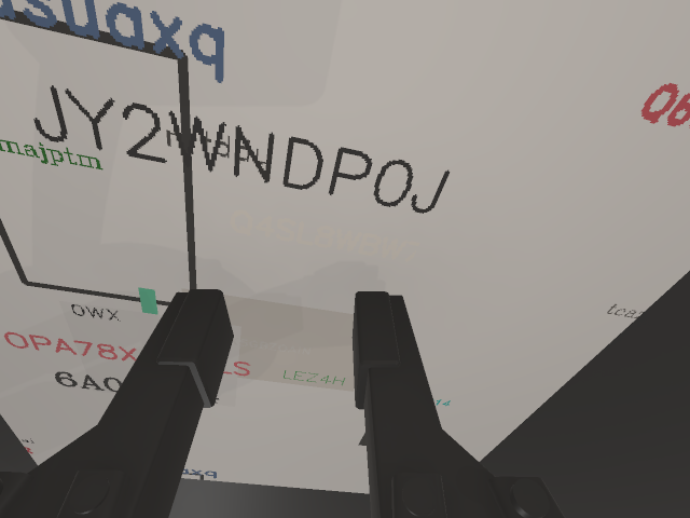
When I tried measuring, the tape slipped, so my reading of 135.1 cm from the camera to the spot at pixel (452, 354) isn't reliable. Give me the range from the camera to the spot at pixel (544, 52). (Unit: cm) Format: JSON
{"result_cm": 6.4}
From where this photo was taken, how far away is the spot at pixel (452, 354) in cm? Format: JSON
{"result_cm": 11.9}
